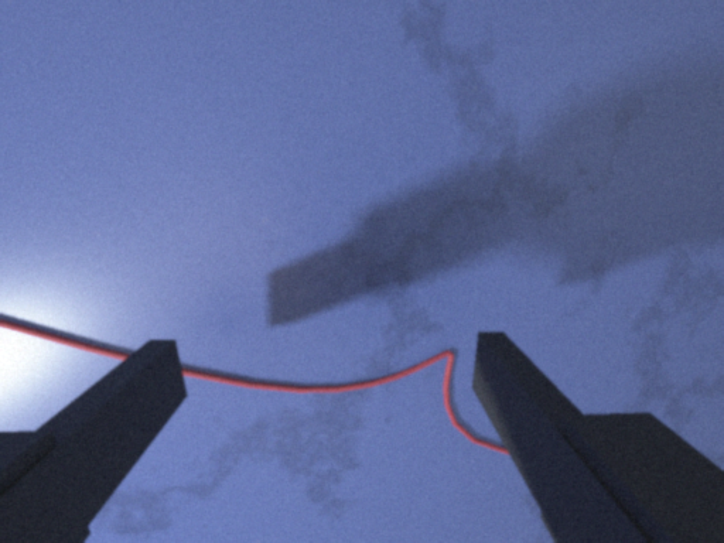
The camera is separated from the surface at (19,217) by 12 centimeters.
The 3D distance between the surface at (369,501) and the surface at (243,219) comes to 17 centimeters.
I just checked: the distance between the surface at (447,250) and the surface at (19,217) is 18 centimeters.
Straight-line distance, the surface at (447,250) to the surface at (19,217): 18 centimeters.
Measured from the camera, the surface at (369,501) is 18 centimeters away.
